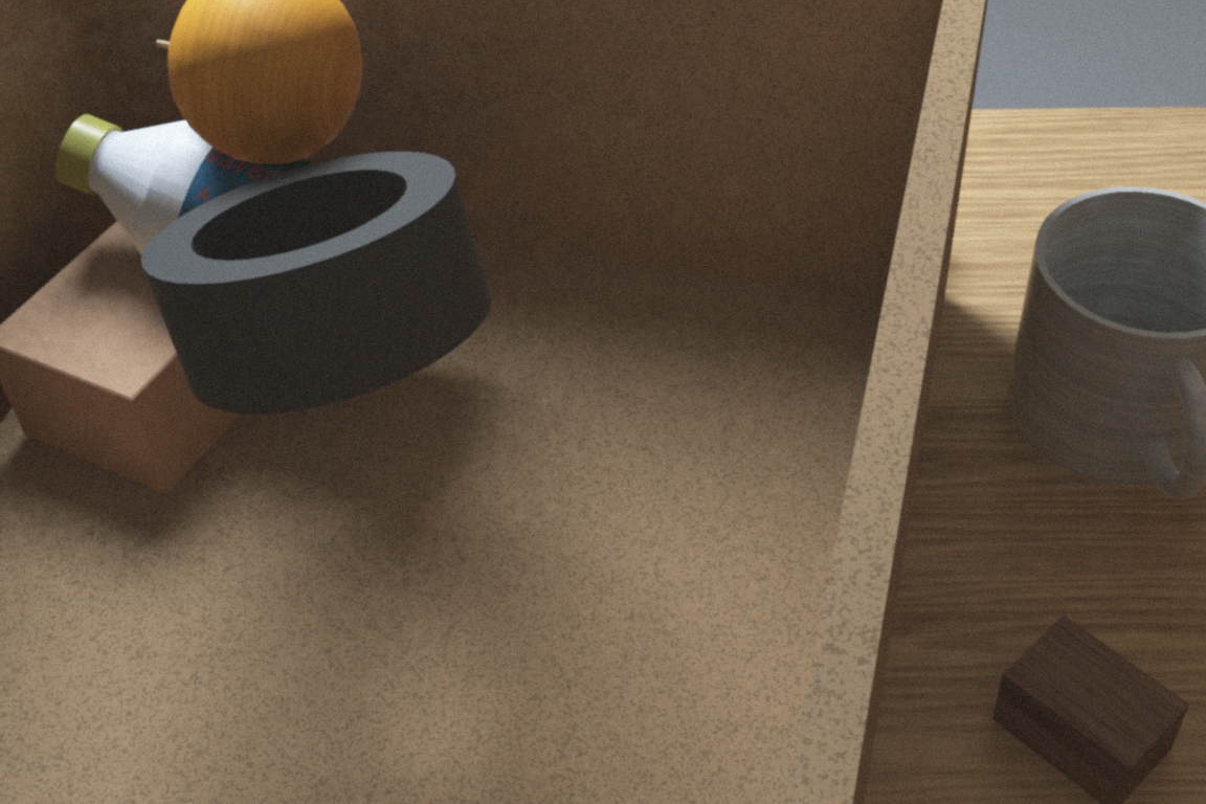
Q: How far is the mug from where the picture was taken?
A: about 605 millimeters
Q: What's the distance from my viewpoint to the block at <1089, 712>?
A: about 538 millimeters
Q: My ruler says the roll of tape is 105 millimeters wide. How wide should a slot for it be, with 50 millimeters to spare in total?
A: 155 millimeters
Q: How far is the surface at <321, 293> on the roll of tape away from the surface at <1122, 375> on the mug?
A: about 303 millimeters
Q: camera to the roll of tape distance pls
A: about 497 millimeters
